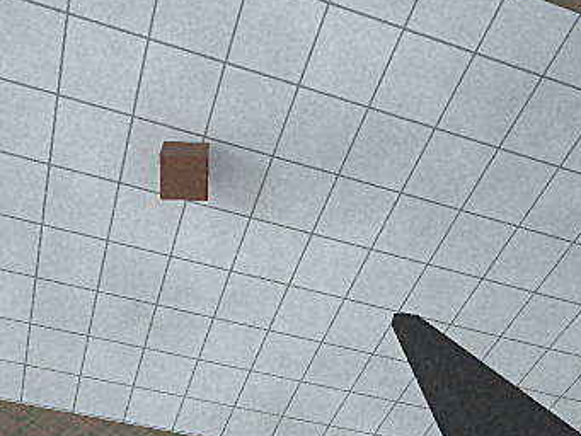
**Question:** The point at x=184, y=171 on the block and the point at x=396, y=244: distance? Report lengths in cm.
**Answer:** I'd say 10.2 cm.

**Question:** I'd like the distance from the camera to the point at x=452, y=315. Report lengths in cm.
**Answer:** It's 23.7 cm away.

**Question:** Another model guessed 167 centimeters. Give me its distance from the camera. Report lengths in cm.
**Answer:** About 23.7 cm.

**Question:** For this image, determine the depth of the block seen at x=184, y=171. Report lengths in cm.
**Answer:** It's roughly 16.4 cm from the lens.

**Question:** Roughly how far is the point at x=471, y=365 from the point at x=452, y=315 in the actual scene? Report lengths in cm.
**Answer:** They're about 16.1 cm apart.

